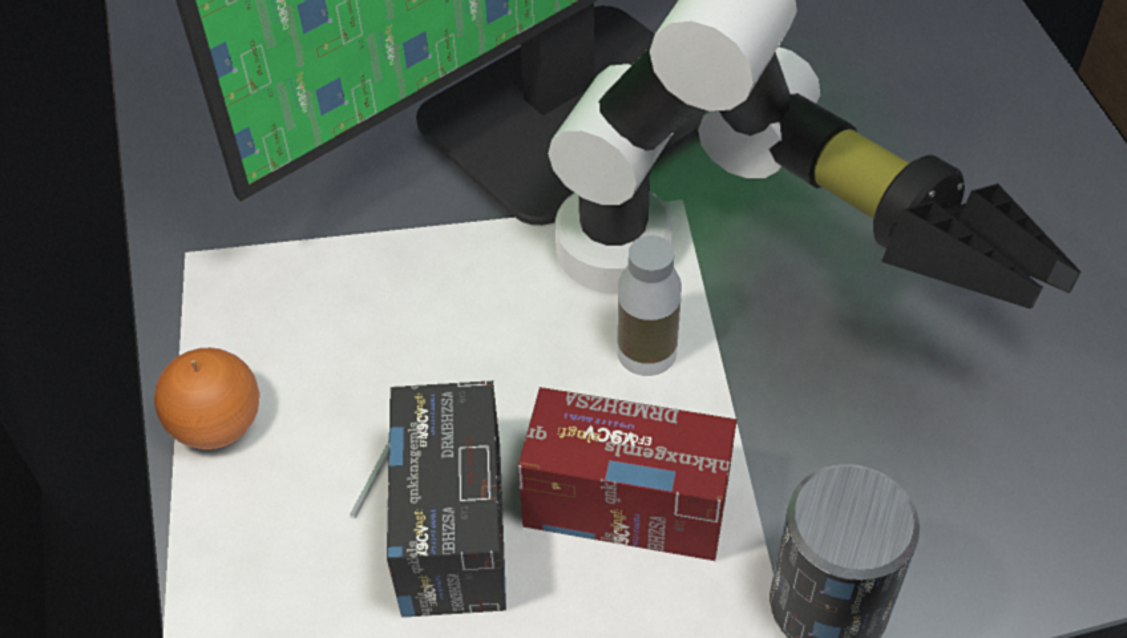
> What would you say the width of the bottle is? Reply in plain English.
Close to 41 mm.
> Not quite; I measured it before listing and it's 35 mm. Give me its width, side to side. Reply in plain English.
I'll go with the given 35 mm.
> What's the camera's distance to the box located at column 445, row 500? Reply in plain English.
Depth: 713 mm.
